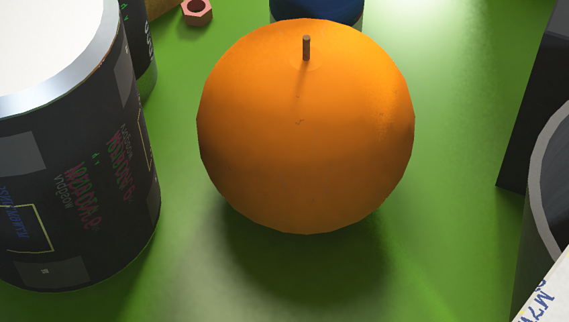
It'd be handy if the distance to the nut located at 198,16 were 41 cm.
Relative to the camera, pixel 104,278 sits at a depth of 32.8 cm.
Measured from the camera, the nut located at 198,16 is 40.5 cm away.
